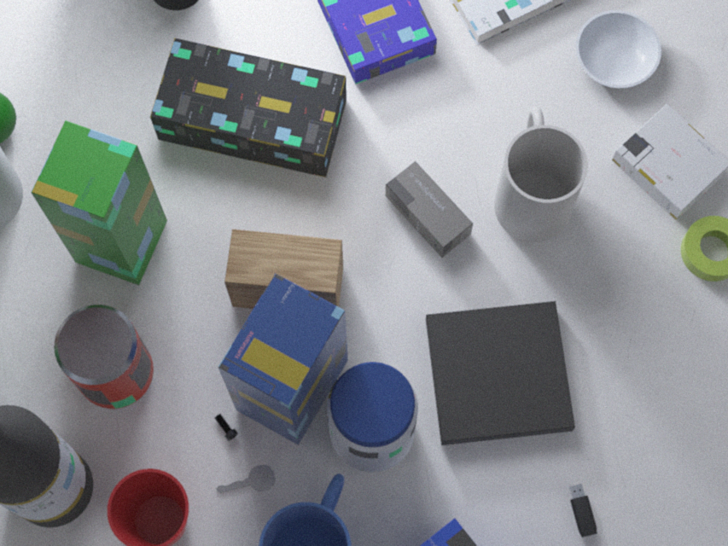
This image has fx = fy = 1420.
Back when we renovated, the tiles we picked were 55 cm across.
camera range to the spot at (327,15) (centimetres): 146
